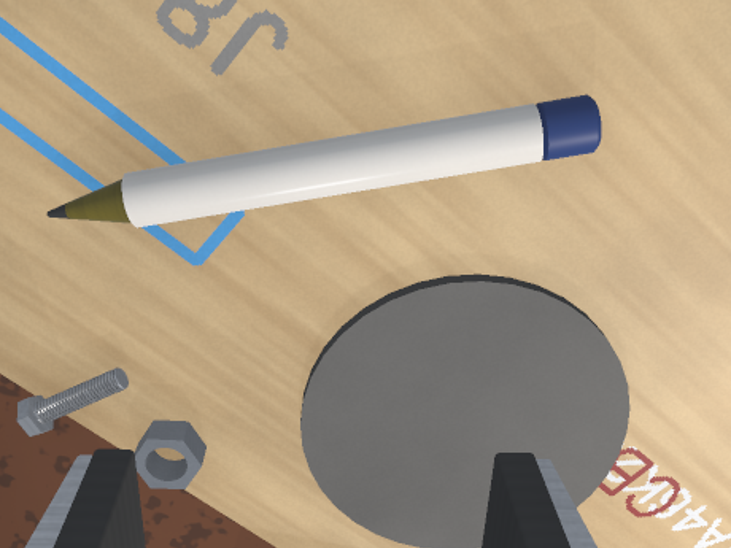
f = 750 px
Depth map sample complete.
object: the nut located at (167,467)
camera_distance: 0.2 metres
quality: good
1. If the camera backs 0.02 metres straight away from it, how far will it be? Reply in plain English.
It works out to 0.22 metres.
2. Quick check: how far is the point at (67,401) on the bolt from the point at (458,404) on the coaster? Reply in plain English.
Measured in 3D, the distance from the point at (67,401) on the bolt to the point at (458,404) on the coaster is 0.1 metres.
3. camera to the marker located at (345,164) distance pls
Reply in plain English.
The depth at the marker located at (345,164) is 0.157 metres.
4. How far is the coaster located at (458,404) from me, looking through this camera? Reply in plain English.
The coaster located at (458,404) has a depth from the camera of 0.193 metres.
